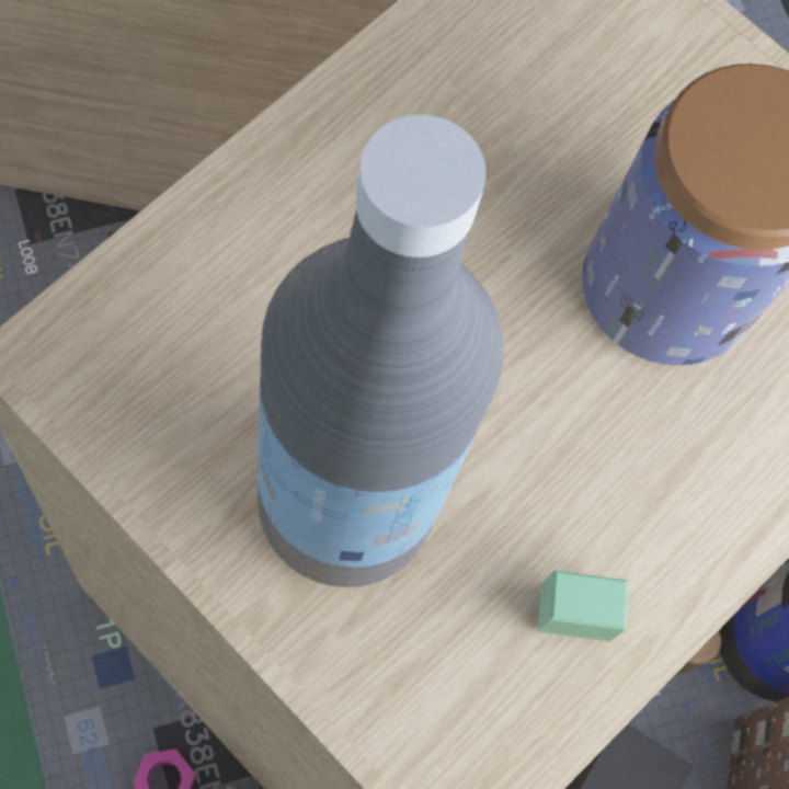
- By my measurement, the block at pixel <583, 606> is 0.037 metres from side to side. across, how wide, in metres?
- 0.037 metres
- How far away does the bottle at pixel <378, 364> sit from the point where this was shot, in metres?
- 0.454 metres
